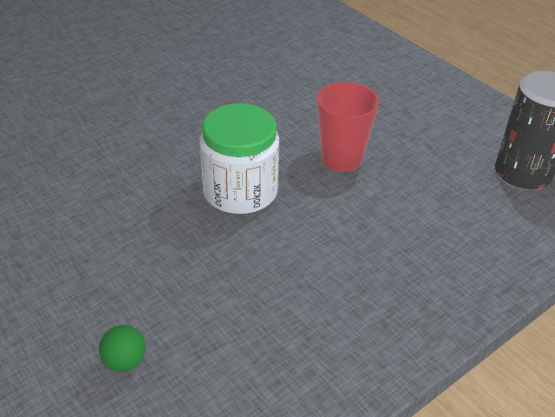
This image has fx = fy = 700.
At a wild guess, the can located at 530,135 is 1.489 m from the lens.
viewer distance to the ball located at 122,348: 0.586 m
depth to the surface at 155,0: 1.119 m
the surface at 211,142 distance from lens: 0.705 m
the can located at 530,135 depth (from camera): 0.748 m
